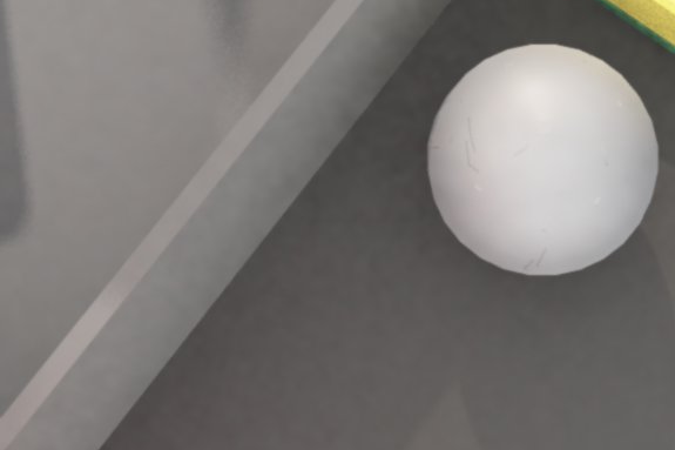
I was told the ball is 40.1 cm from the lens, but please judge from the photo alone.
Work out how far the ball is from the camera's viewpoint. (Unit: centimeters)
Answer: 45.3 centimetres
